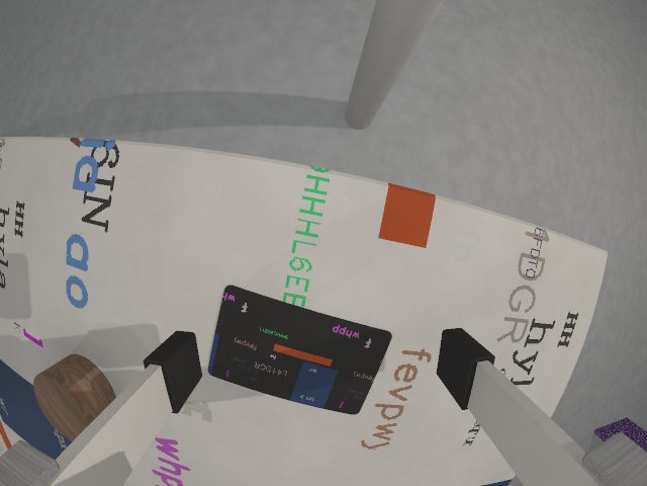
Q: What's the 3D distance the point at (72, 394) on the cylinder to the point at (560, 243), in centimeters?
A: roughly 30.2 centimeters
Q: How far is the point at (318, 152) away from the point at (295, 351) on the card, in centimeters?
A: roughly 82.2 centimeters
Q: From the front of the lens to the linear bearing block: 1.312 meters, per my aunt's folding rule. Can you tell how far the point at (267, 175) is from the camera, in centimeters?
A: roughly 13.2 centimeters
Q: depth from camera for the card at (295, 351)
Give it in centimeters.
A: roughly 13.9 centimeters
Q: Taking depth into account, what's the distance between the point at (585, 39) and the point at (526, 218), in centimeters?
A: roughly 118.3 centimeters
